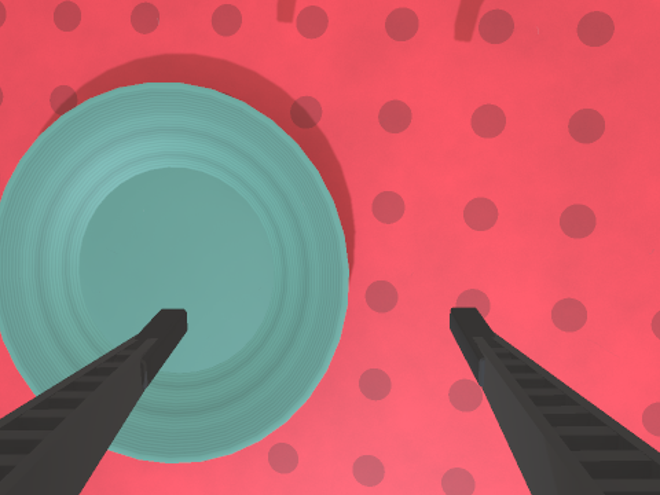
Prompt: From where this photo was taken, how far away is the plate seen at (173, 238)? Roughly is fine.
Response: roughly 31 cm

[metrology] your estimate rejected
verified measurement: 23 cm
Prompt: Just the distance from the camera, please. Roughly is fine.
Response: 23 cm

